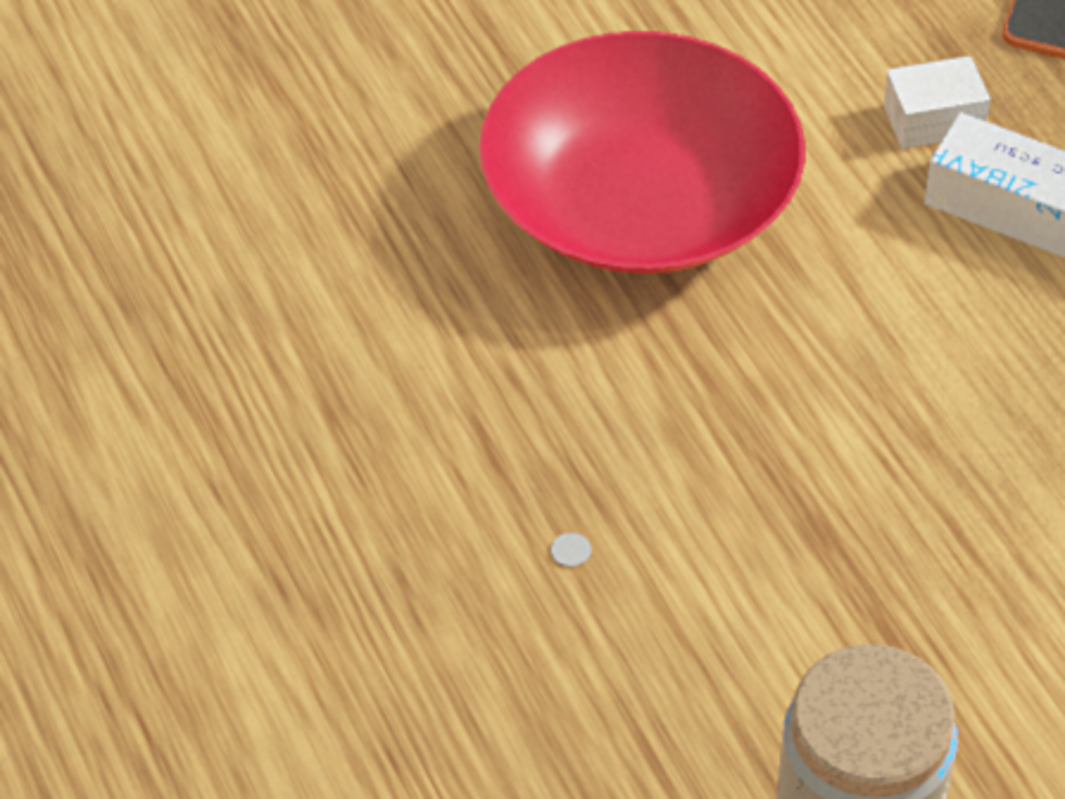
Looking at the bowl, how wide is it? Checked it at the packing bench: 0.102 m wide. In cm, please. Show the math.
Actual span ≈ 10.2 cm (from the question)
No estimate is needed, so the answer is 10.2 cm.
